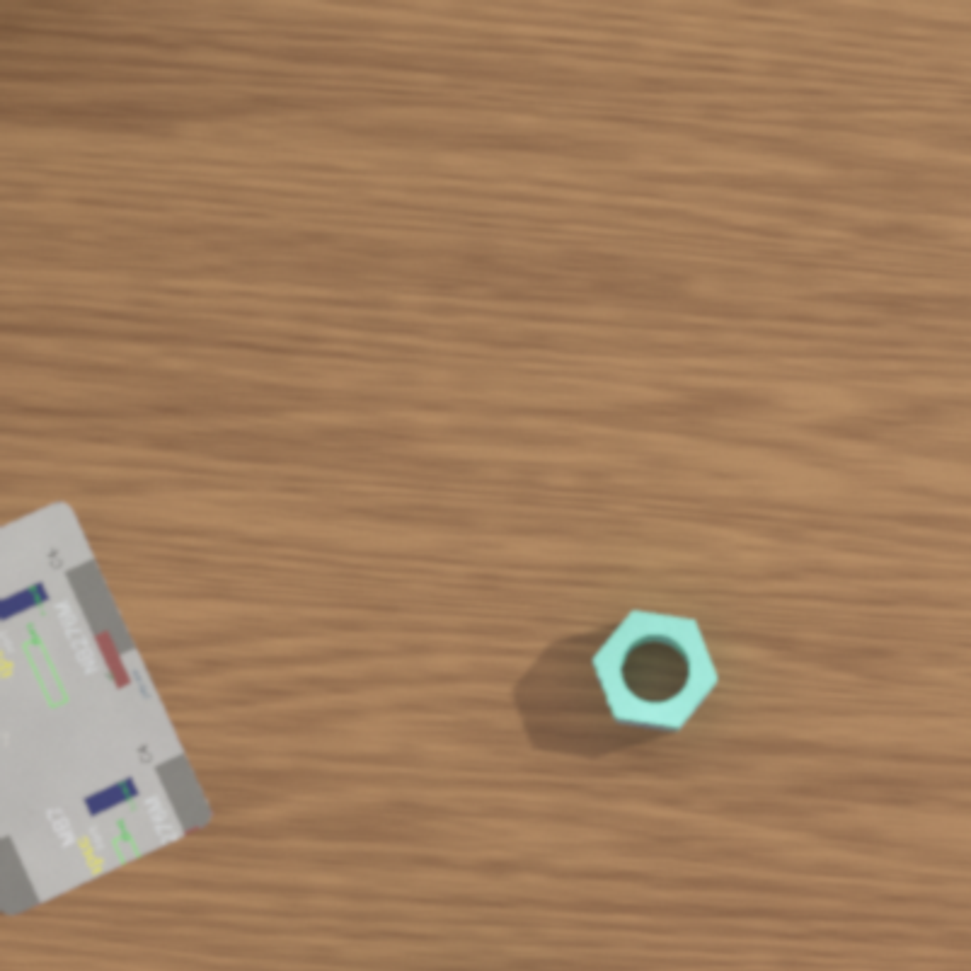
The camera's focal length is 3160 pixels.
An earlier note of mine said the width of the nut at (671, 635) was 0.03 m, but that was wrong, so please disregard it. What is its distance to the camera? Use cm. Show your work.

Physical size ≈ 2.9 cm
Opposite edges: (594, 662), (716, 680)
Size in the image = √((716 − 594)² + (680 − 662)²) = 123 px
Depth = focal length × physical size / size in the image = 3160 × 2.9 / 123 = 74.5 cm
